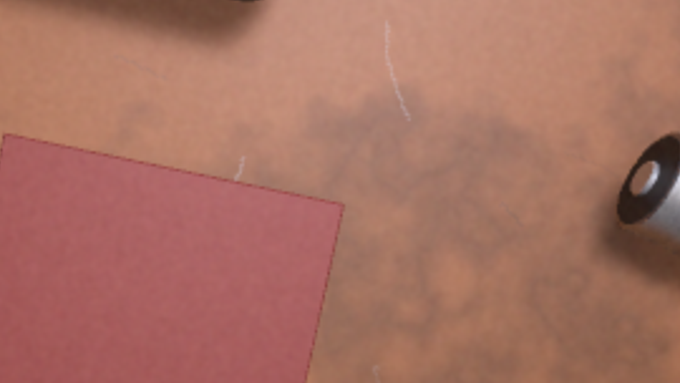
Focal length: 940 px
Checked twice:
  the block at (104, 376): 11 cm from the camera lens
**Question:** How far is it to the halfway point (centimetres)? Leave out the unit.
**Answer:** 5.5

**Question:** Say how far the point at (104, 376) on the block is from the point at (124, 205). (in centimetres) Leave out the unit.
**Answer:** 2.1

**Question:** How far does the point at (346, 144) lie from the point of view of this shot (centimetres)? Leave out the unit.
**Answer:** 15.9

